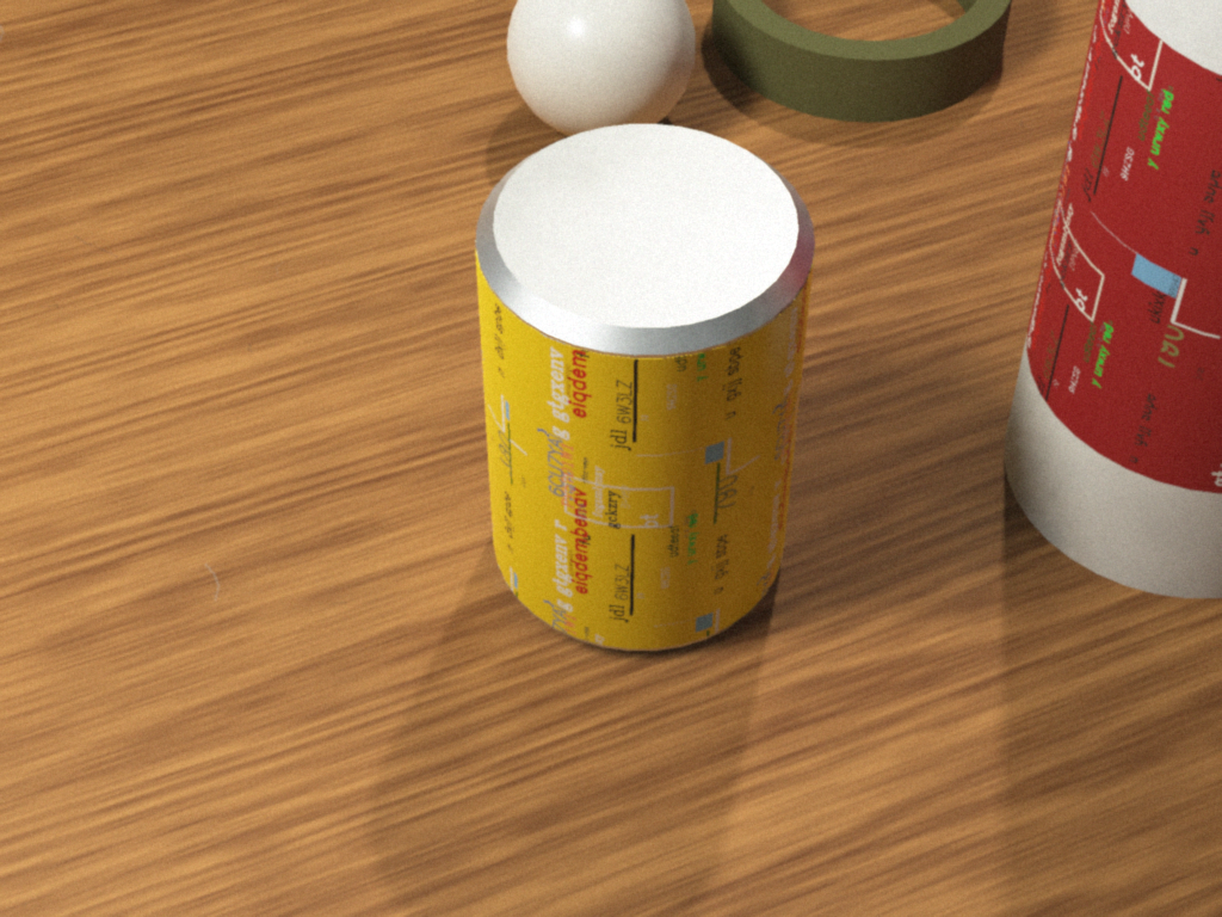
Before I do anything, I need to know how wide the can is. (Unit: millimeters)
71 mm
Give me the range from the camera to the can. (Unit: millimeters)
431 mm
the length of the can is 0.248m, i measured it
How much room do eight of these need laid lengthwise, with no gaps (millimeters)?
1984 mm
